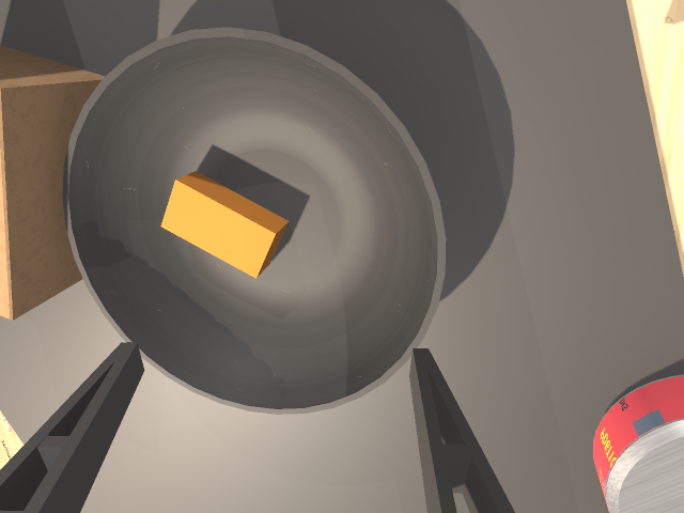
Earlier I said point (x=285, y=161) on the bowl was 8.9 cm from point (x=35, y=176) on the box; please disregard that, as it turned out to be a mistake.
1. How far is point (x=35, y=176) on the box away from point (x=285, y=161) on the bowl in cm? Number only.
10.2
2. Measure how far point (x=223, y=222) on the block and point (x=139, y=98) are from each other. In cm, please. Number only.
6.1
